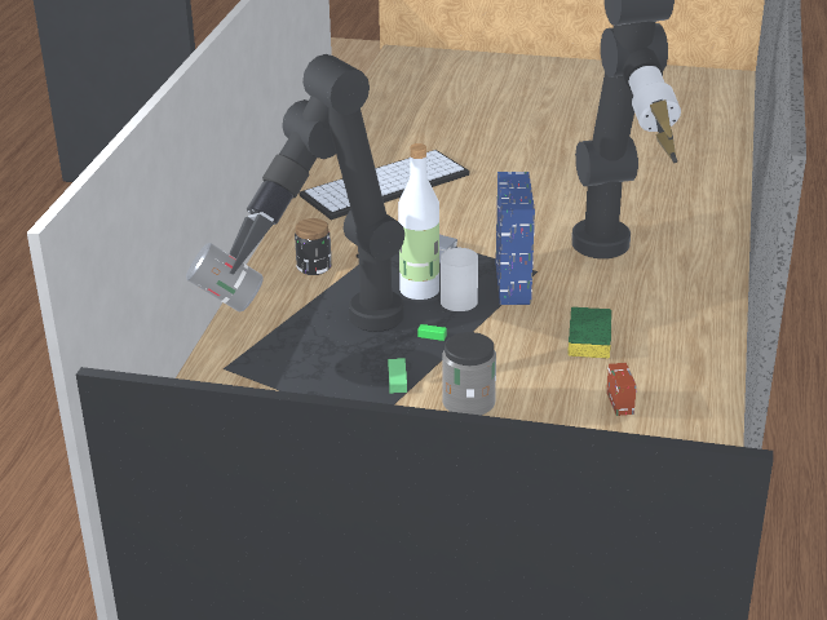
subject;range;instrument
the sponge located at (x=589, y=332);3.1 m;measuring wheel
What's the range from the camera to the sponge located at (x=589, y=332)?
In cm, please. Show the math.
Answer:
Depth = 310.0 cm (as stated)
So the depth is 310.0 cm.
